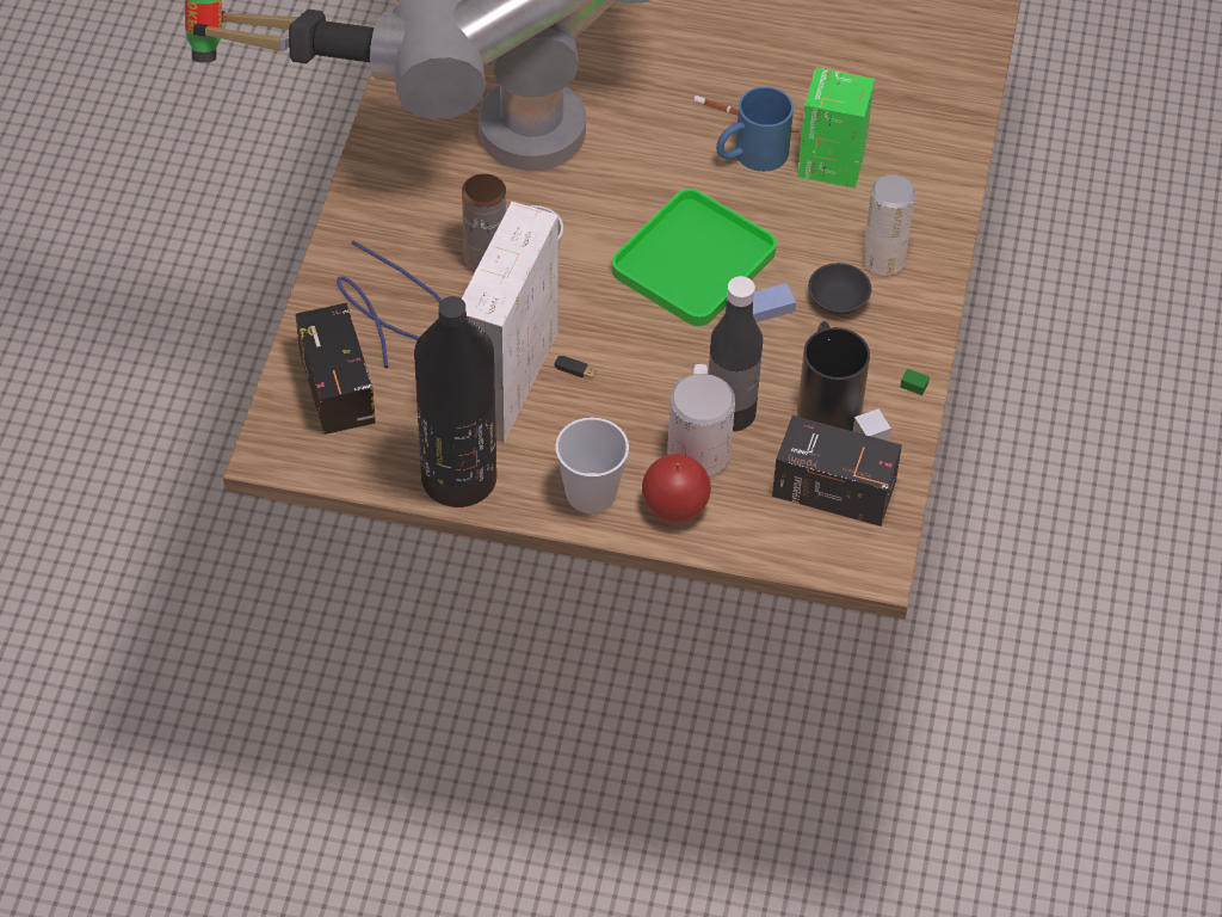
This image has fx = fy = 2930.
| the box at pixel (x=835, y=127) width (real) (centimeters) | 8 |
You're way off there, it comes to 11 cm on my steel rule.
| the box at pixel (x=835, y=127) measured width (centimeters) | 11 |
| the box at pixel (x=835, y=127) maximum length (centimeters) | 20 |
